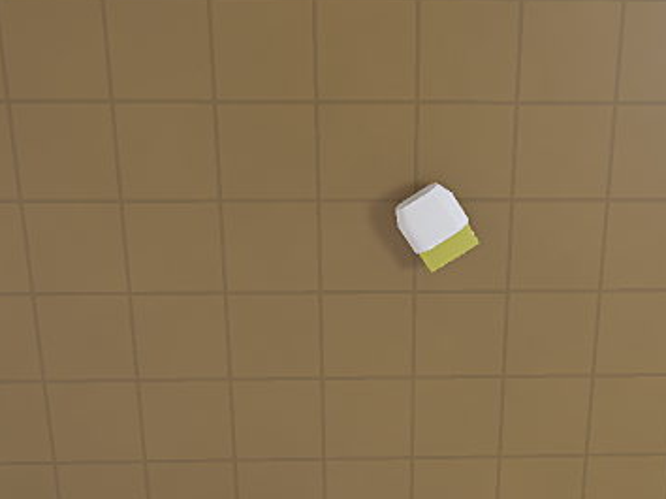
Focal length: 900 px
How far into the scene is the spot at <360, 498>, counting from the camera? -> Approximately 14.7 inches
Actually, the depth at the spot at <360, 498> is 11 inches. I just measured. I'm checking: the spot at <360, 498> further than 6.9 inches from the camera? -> Yep
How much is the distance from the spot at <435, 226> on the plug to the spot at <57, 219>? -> Approximately 4.1 inches
